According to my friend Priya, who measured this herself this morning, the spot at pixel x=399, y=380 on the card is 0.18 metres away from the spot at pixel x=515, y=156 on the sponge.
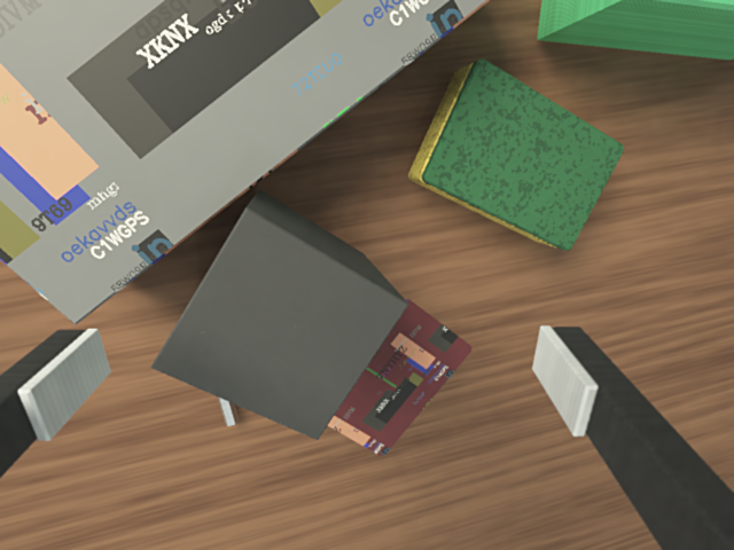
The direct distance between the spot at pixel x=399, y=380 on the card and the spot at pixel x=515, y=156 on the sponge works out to 0.18 metres.
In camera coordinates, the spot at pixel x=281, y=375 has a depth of 0.182 metres.
